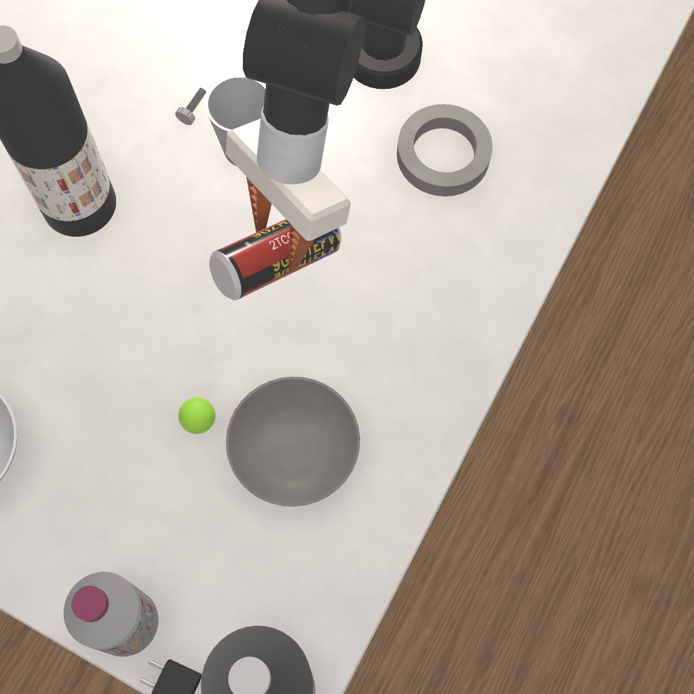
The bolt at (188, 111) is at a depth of 124 cm.
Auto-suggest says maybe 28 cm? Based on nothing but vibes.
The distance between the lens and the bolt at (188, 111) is 124 cm.
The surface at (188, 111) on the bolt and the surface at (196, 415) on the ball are 39 cm apart.
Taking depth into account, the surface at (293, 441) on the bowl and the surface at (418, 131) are 41 cm apart.
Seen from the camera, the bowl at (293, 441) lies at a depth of 112 cm.
